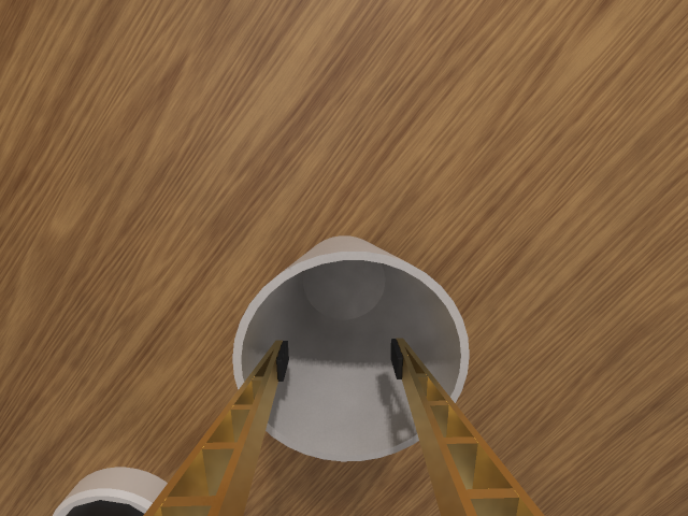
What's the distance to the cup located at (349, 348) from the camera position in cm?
Its depth is about 18.2 cm.
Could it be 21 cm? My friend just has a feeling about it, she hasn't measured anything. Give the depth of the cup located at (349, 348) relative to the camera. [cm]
About 18.2 cm.
